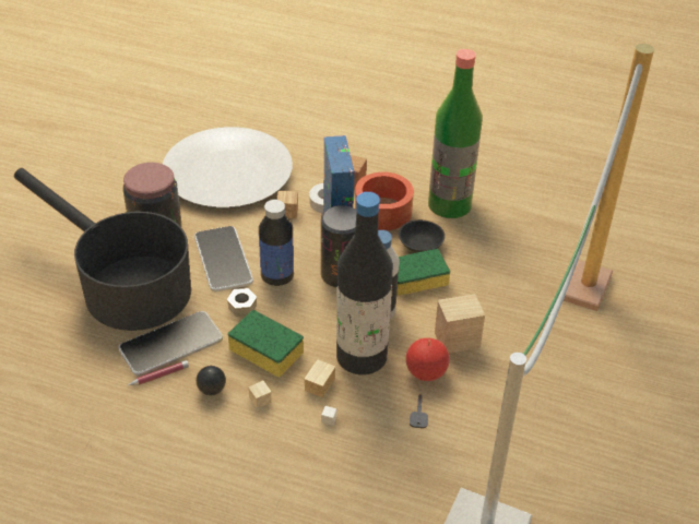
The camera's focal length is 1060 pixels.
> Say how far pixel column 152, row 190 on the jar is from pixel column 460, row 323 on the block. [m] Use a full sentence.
From pixel column 152, row 190 on the jar to pixel column 460, row 323 on the block it is 0.53 metres.
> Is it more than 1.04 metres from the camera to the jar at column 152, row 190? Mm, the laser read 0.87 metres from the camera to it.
nope
